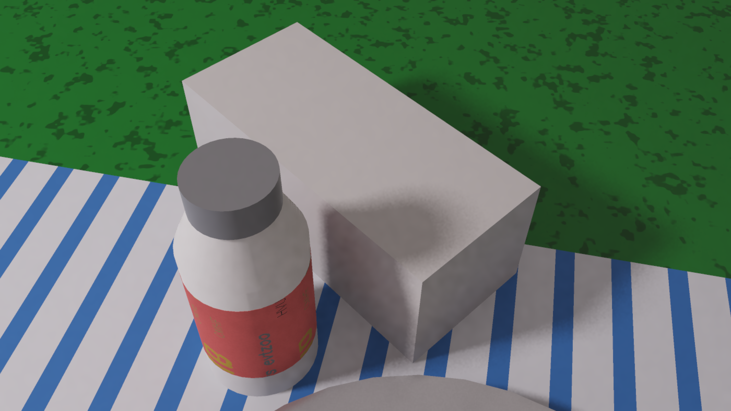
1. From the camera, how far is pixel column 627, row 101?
38.5 centimeters
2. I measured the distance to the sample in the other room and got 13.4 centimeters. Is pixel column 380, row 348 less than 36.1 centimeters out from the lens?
yes
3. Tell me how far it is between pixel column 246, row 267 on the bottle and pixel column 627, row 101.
25.8 centimeters
